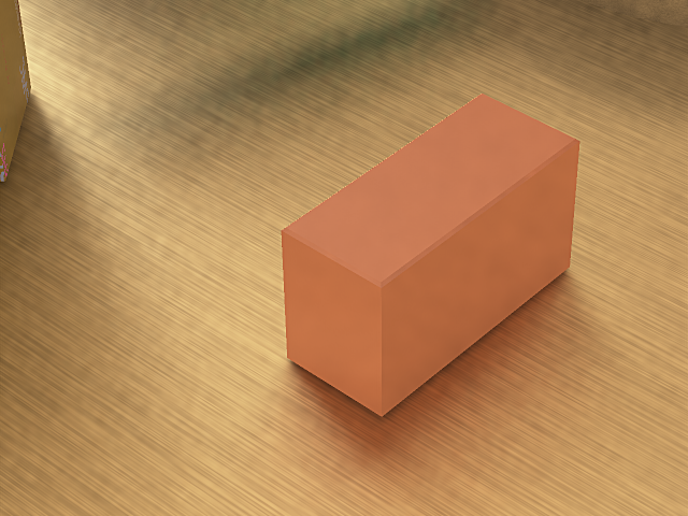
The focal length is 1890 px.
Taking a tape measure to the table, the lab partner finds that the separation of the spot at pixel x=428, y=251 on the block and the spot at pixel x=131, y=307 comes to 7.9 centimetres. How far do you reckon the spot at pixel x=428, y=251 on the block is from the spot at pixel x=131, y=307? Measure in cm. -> 7.9 centimetres.
